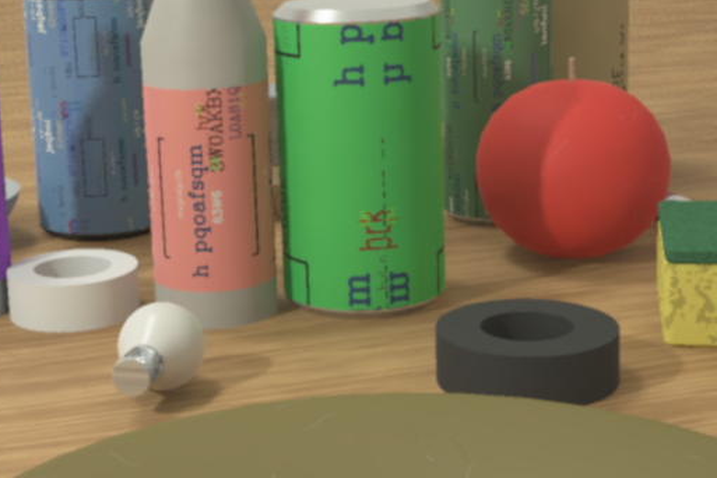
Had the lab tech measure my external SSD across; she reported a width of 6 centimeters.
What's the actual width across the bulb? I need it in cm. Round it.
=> 3 centimeters
